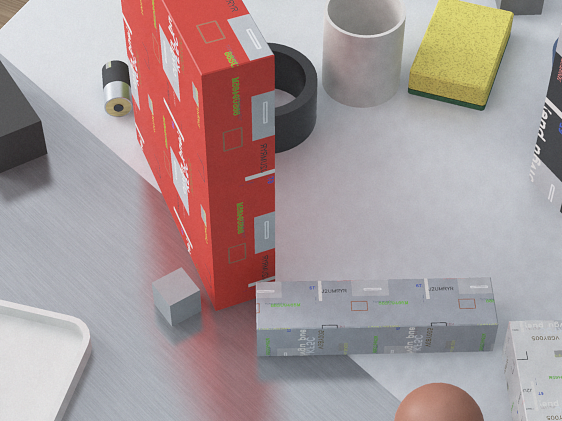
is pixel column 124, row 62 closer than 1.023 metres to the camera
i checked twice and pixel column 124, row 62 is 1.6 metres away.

Nope

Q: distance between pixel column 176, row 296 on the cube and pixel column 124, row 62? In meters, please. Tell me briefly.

It comes to 0.39 metres.

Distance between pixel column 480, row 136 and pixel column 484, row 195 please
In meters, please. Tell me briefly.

I get 0.089 metres.

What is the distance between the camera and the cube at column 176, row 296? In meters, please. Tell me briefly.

The depth is 1.326 metres.

